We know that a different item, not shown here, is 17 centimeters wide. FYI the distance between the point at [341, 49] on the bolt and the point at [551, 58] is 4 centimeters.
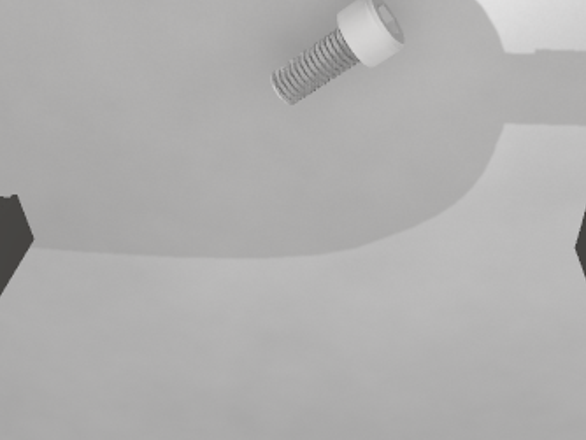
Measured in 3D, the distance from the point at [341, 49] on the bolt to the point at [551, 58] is 4 centimeters.
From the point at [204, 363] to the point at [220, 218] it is 5.6 centimeters.
